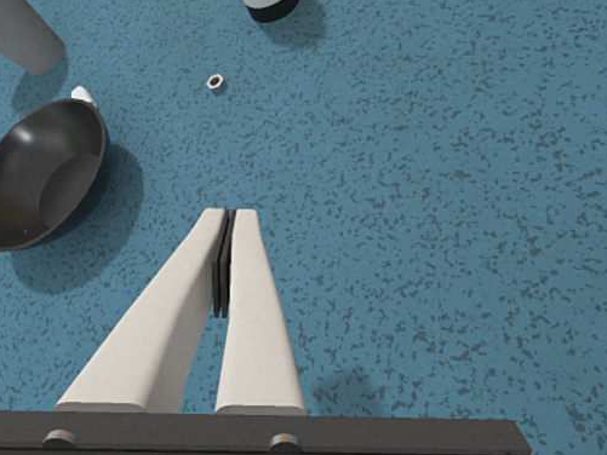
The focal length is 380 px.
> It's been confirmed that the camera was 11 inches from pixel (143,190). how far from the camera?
11 inches
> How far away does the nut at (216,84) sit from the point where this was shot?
11.8 inches
